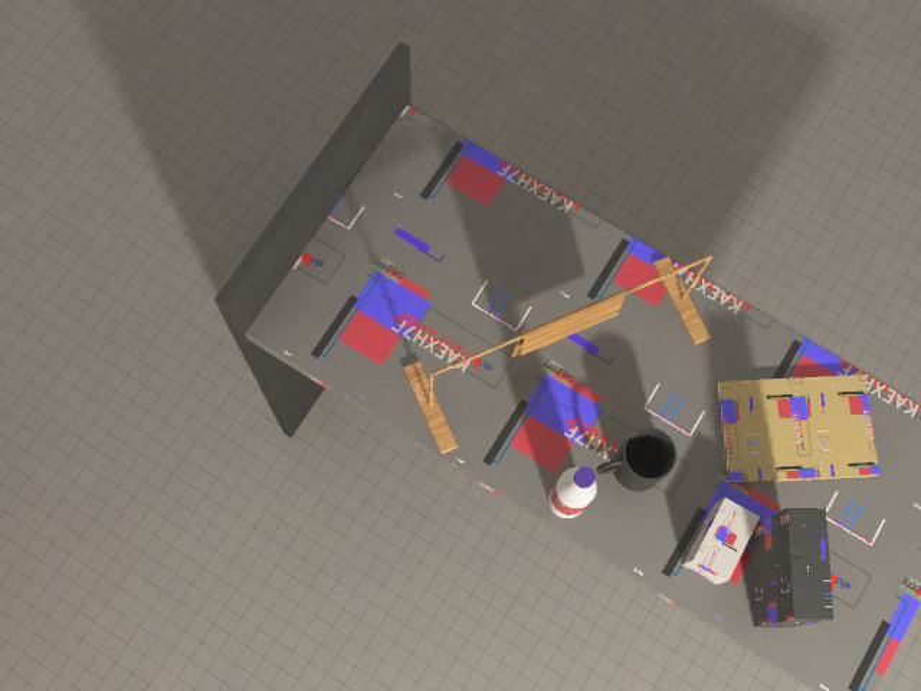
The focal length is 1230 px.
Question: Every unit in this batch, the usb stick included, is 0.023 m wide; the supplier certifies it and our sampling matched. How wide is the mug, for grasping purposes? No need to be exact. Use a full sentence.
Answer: In reality, the mug is 0.1 m wide.

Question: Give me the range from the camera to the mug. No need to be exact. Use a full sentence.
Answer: Measured from the camera, the mug is 2 m away.

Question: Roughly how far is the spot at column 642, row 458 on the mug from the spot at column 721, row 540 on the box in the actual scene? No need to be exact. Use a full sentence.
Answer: A straight line from the spot at column 642, row 458 on the mug to the spot at column 721, row 540 on the box would be 0.2 m long.

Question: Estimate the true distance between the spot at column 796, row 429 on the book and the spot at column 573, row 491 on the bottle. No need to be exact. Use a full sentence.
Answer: The segment joining the spot at column 796, row 429 on the book and the spot at column 573, row 491 on the bottle has a length of 0.4 m.

